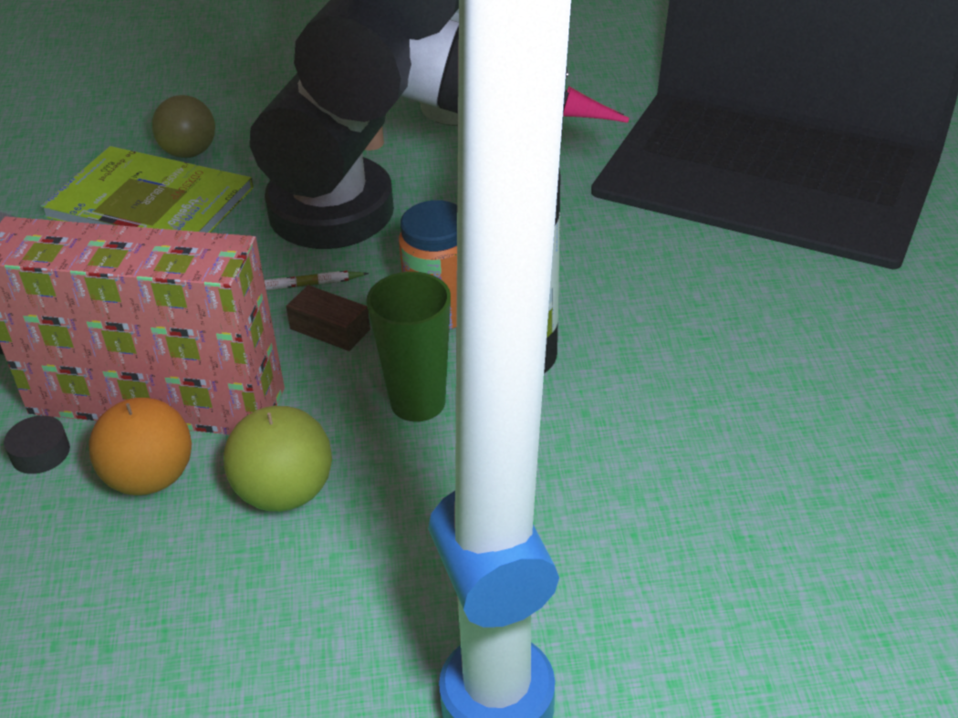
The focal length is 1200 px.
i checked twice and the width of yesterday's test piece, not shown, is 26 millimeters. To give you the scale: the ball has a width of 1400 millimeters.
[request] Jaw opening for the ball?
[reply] Roughly 65 millimeters. The 1400 millimeters figure must have the wrong number or unit.
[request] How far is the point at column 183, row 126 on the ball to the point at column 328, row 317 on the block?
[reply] roughly 345 millimeters
